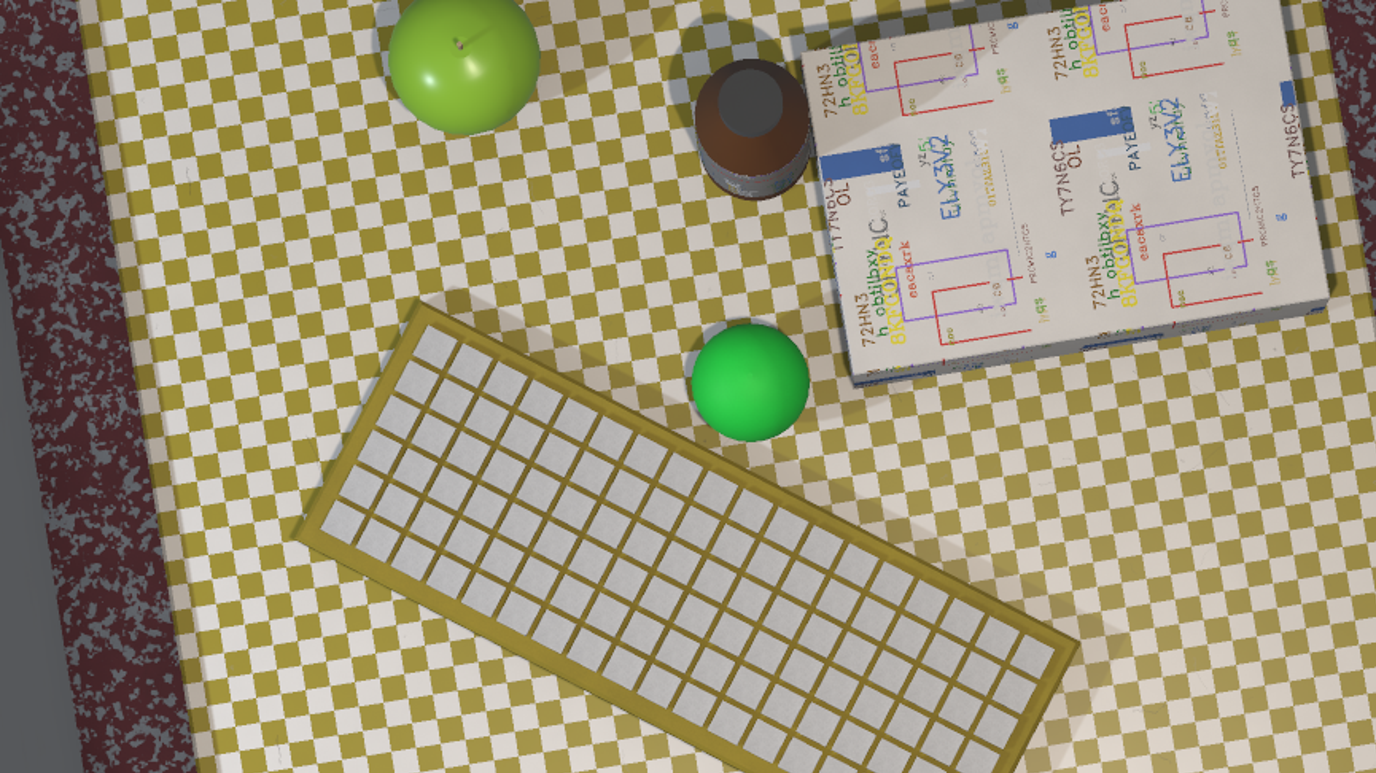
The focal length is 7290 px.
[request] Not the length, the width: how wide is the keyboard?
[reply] About 0.13 m across.
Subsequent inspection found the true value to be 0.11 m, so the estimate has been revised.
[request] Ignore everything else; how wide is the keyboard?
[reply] I'll go with the given 0.11 m.
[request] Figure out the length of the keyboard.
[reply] 0.3 m end to end.
